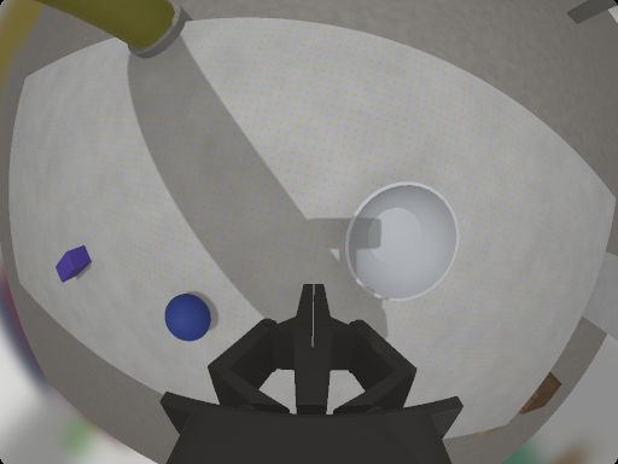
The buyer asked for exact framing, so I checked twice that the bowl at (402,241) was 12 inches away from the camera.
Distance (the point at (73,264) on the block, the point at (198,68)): 17 inches
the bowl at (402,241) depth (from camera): 12 inches
